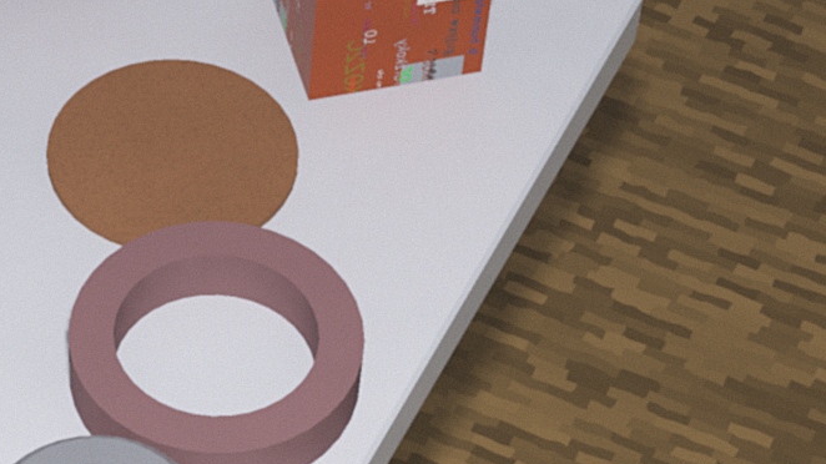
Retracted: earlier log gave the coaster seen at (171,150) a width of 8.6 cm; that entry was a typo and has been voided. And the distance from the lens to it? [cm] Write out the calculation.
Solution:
Physical span ≈ 9.9 cm
Opposite edges: (48, 164), (294, 131)
Apparent span = √((294 - 48)² + (164 - 131)²) = 248 px
Focal length ≈ 3090 px
Depth = focal length · physical span / apparent span = 3090 · 9.9 / 248 = 123.4 cm
